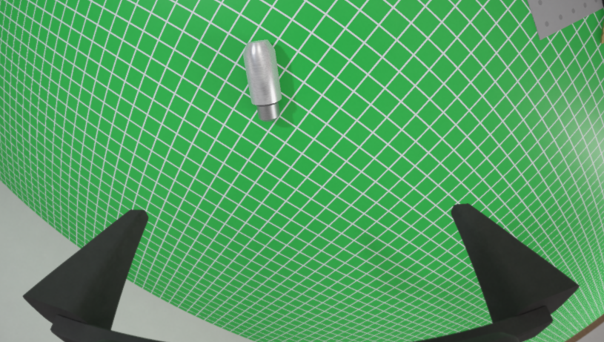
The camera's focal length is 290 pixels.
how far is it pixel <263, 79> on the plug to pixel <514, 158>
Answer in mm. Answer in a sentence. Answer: As the crow flies, pixel <263, 79> on the plug to pixel <514, 158> is 218 mm.
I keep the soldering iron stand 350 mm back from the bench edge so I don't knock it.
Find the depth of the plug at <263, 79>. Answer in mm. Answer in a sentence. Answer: Along the camera's viewing axis, the plug at <263, 79> is 171 mm out.
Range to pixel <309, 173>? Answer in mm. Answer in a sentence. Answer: Along the camera's viewing axis, pixel <309, 173> is 230 mm out.
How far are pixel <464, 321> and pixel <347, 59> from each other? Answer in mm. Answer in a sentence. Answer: The segment joining pixel <464, 321> and pixel <347, 59> has a length of 414 mm.
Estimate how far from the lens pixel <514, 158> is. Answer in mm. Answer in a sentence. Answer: Seen from the camera, pixel <514, 158> lies at a depth of 204 mm.
